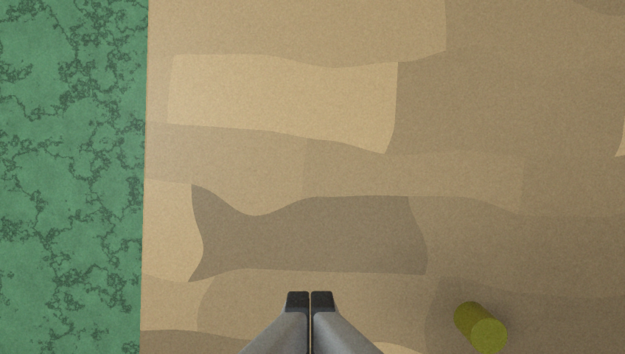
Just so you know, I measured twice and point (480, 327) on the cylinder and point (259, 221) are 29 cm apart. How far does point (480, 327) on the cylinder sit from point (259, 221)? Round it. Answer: 29 cm
